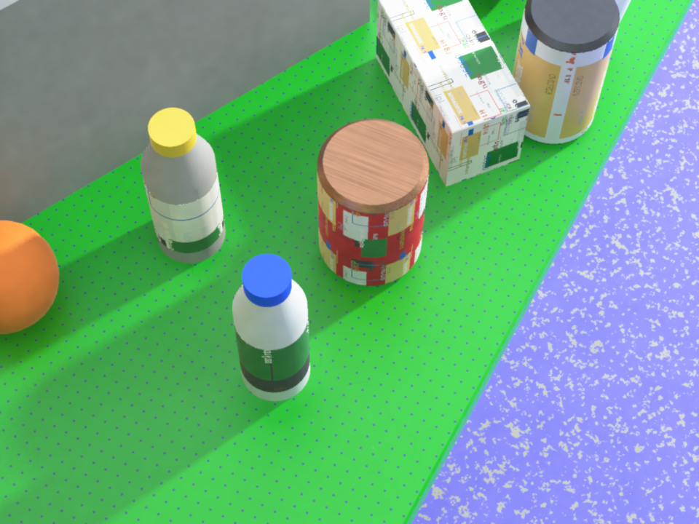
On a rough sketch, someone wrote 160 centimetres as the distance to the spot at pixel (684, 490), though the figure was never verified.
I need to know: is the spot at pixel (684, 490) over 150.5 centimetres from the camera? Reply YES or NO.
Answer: YES
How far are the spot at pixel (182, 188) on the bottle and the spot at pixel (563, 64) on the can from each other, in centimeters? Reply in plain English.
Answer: Somewhere around 27.6 centimetres.
